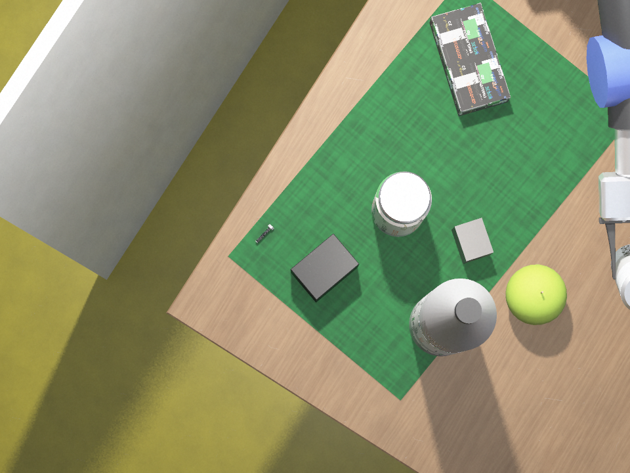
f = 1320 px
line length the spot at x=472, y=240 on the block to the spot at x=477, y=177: 0.3 ft
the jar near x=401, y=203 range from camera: 5.7 ft
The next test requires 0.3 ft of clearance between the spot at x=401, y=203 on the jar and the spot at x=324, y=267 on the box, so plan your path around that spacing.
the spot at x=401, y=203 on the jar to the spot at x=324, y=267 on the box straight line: 0.5 ft
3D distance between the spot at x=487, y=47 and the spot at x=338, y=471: 3.5 ft
